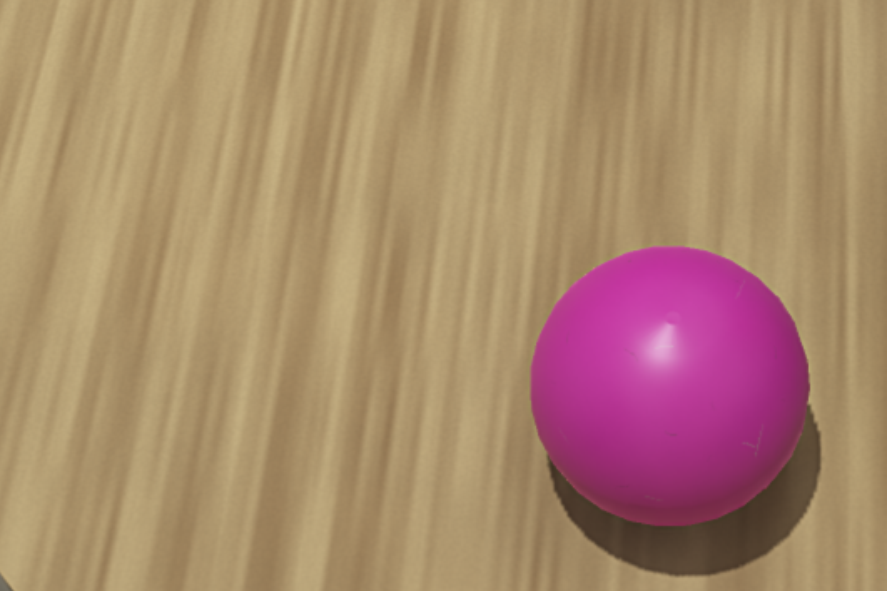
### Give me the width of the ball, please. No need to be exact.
4 cm

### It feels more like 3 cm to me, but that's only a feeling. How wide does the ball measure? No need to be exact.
4 cm

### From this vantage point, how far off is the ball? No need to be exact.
27 cm

